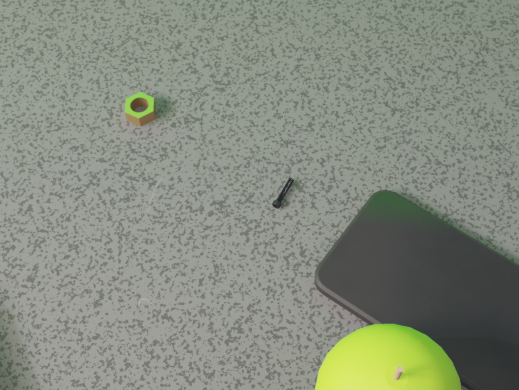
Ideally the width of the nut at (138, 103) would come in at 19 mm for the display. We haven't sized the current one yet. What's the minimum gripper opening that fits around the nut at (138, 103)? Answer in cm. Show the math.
Distance ~ 44.8 cm
Edges: (125, 109), (155, 109)
Apparent span = 155 - 125 = 30 px
Focal length ~ 800 px
Actual span = distance * apparent span / focal length = 44.8 * 30 / 800 = 1.7 cm
